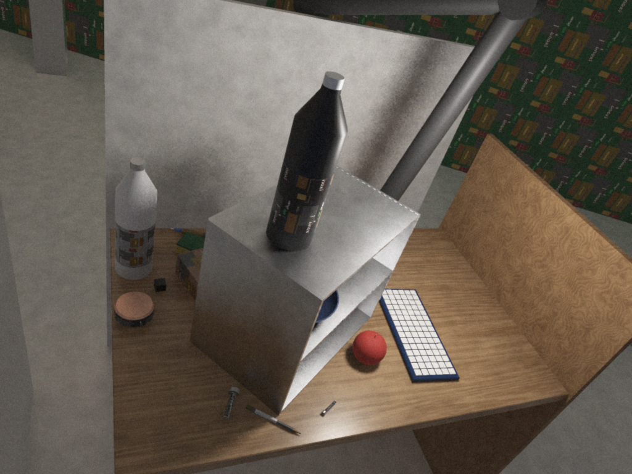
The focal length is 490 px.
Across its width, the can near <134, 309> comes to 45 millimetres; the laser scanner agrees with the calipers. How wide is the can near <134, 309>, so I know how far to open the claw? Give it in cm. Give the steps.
True span = 4.5 cm (your figure)
Answer: 4.5 cm
